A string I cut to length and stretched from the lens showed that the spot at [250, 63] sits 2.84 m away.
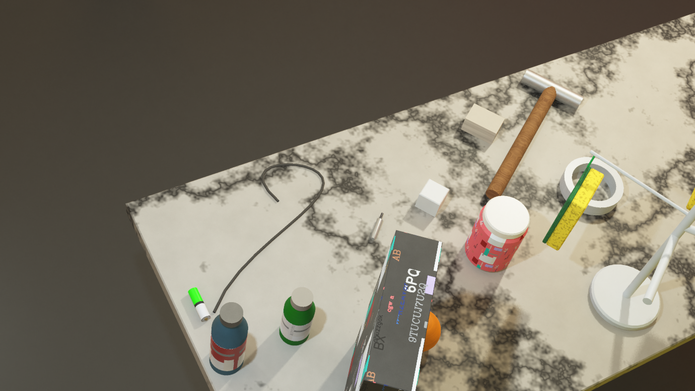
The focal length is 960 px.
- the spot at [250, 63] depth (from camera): 2.84 m.
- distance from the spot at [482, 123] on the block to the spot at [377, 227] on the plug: 0.32 m.
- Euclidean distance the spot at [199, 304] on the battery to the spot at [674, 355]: 1.47 m.
